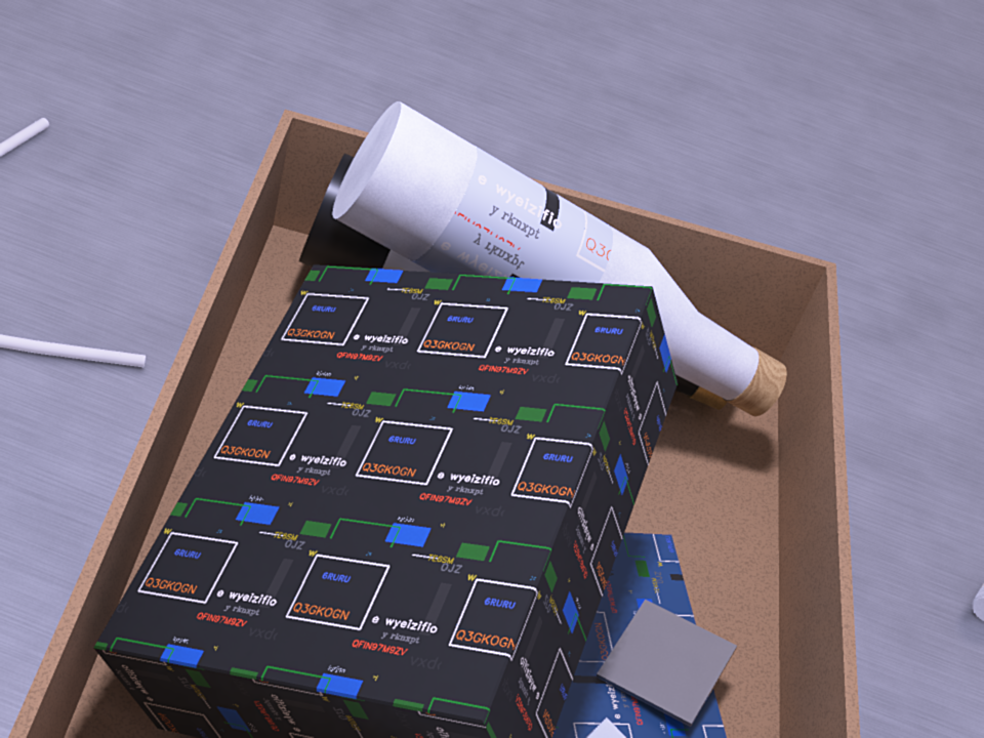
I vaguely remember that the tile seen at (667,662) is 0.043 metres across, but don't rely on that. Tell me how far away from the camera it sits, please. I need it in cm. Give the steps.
True size ≈ 4.5 cm
Endpoints: (621, 637), (714, 686)
Size in the image = √((714 - 621)² + (686 - 637)²) = 105 px
Focal length ≈ 1550 px
Distance = focal length × true size / size in the image = 1550 × 4.5 / 105 = 66.4 cm
